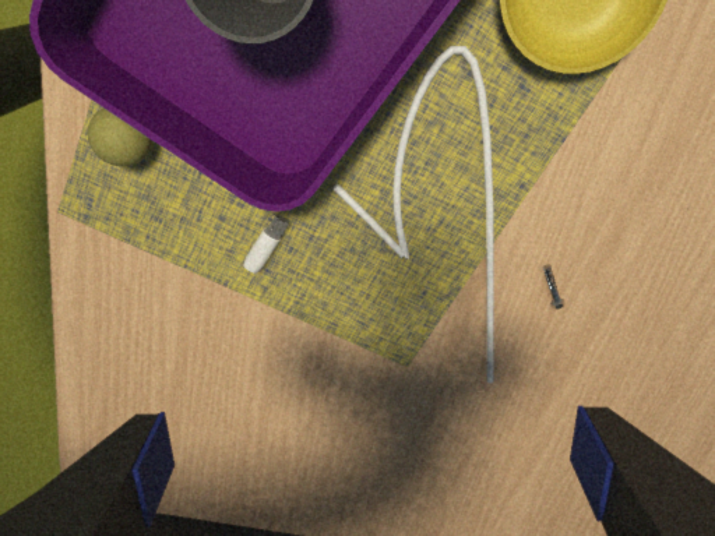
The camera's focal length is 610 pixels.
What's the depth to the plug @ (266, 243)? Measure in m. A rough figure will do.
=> 0.44 m
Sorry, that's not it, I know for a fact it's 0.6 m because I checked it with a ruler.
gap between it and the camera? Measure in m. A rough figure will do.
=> 0.6 m
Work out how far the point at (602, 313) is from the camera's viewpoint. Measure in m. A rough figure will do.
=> 0.65 m
